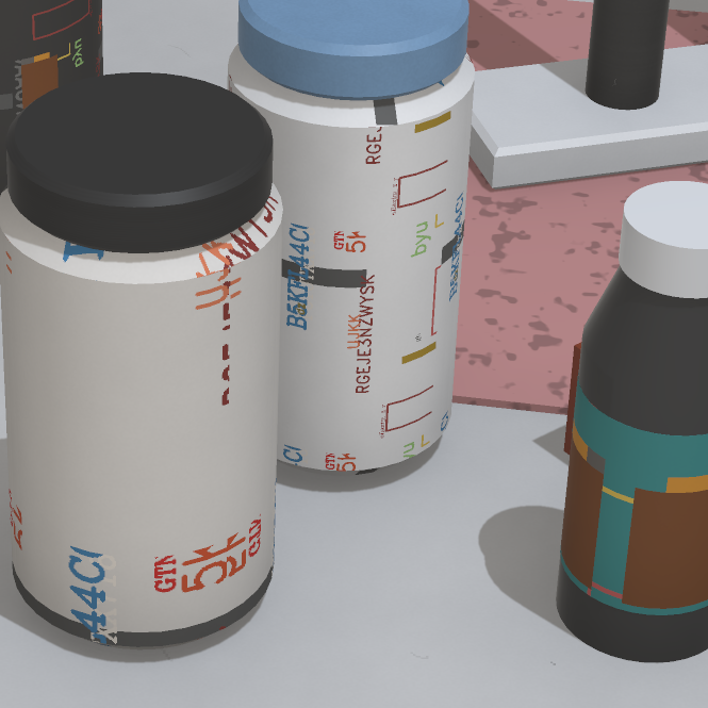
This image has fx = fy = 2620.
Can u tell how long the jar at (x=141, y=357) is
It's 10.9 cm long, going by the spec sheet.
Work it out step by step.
True size = 10.9 cm (from the question)
There's nothing to calculate: the length is 10.9 cm.
